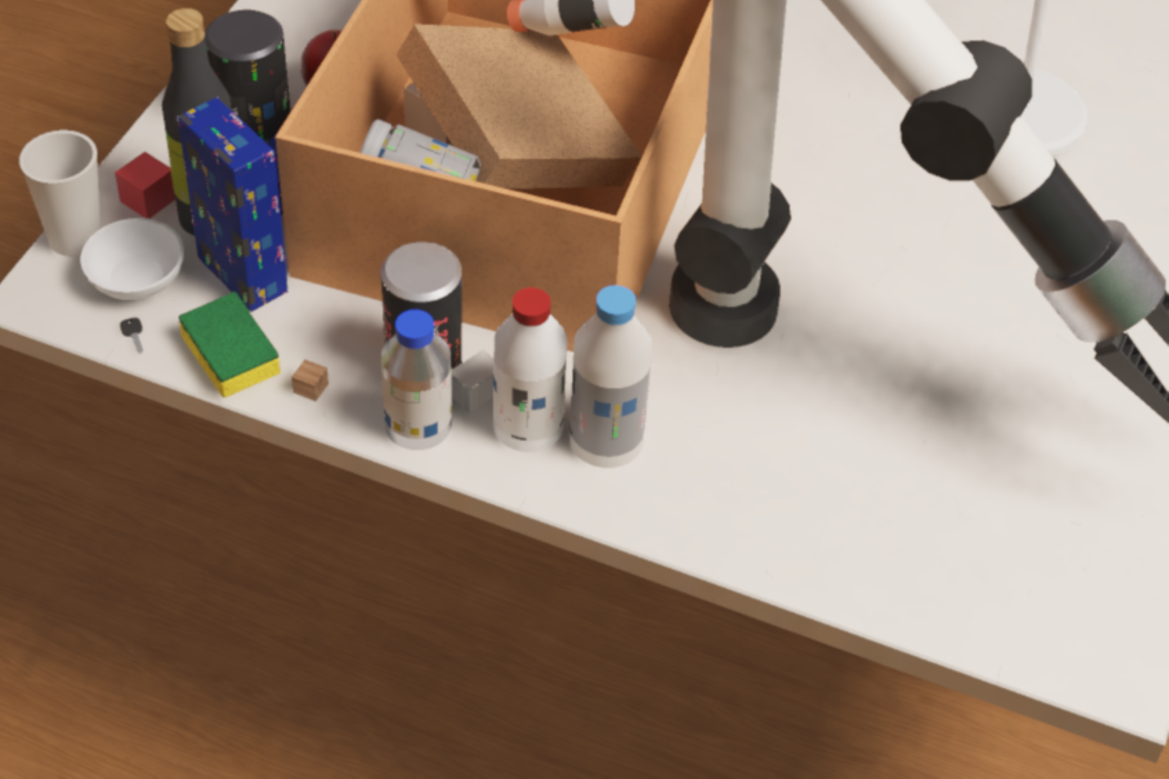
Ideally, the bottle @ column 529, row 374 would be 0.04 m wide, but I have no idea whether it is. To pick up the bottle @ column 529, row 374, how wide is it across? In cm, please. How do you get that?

Distance from the camera ≈ 159.0 cm
Edge pixels: (493, 370), (565, 370)
Size in the image = 565 − 493 = 72 px
Focal length ≈ 2000 px
Physical size = distance from the camera × size in the image ÷ focal length = 159.0 × 72 ÷ 2000 = 5.7 cm
